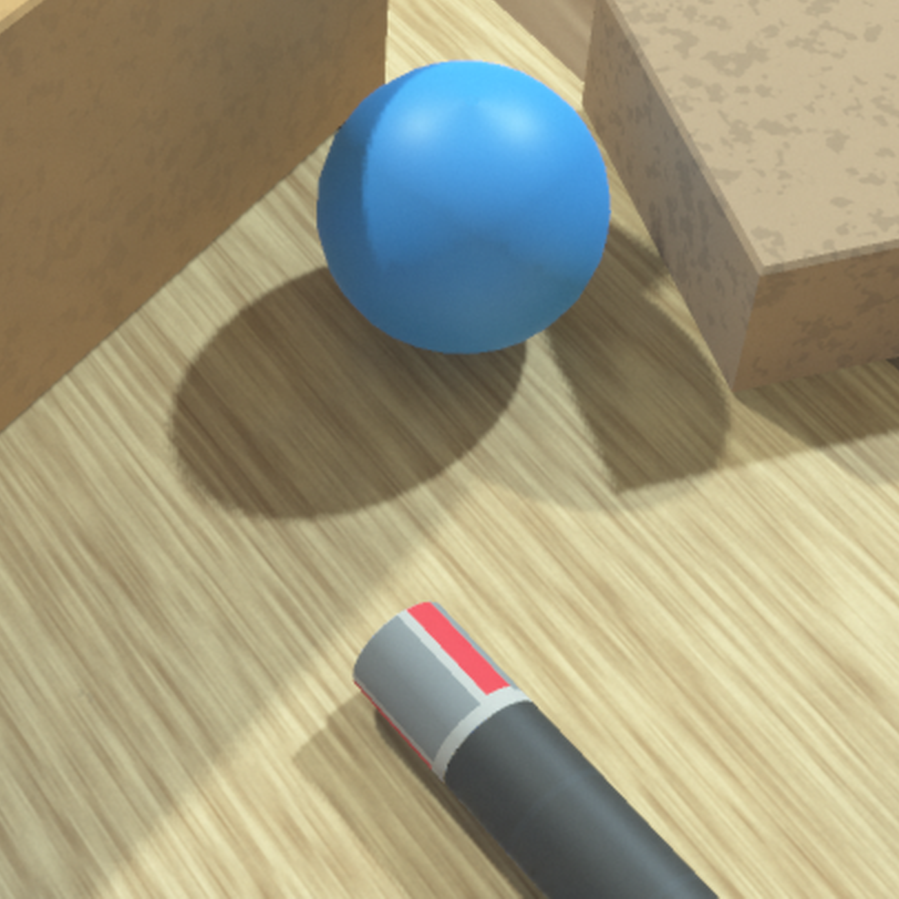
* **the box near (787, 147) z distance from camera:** 29.8 cm
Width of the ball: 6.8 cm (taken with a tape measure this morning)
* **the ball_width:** 6.8 cm
